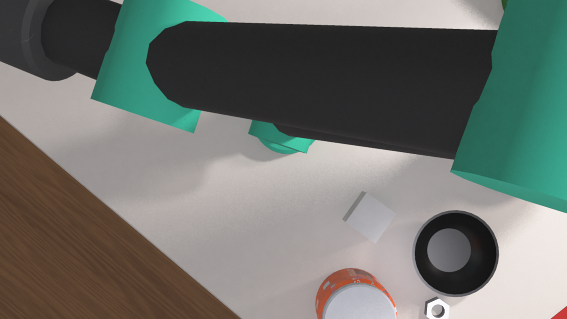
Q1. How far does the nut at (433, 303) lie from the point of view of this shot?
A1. Approximately 76.7 centimetres.

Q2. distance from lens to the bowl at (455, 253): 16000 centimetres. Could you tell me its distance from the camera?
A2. About 77.7 centimetres, going by the photo. Is 16000 centimetres a typo?

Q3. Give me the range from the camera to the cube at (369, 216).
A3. I'd say 74 centimetres.

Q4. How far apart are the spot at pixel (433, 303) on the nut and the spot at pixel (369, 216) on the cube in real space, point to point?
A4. About 13.4 centimetres apart.

